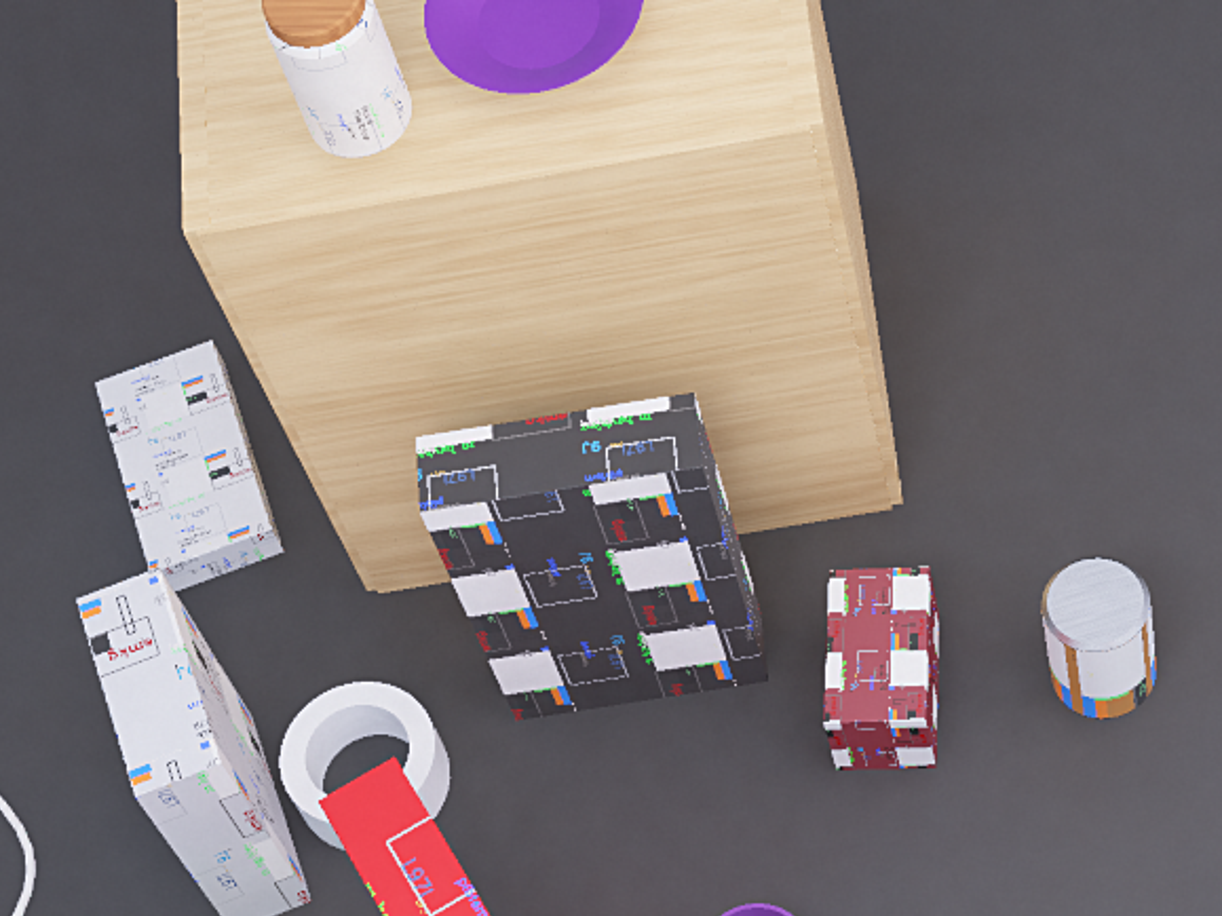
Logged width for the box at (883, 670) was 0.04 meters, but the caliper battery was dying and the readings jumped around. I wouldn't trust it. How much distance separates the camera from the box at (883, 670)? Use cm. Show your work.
Real size ~ 7.8 cm
Endpoints: (826, 669), (938, 669)
Size in the image = 938 - 826 = 112 px
Focal length ~ 3350 px
Depth = focal length * real size / size in the image = 3350 * 7.8 / 112 = 233.3 cm
